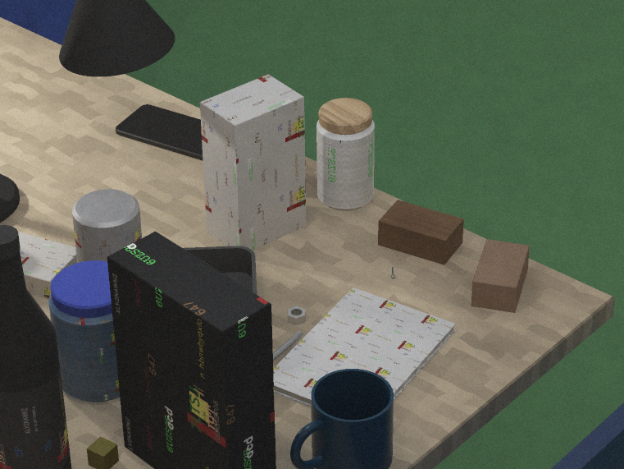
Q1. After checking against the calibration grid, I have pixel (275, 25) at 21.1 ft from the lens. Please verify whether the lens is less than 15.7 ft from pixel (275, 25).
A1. nope

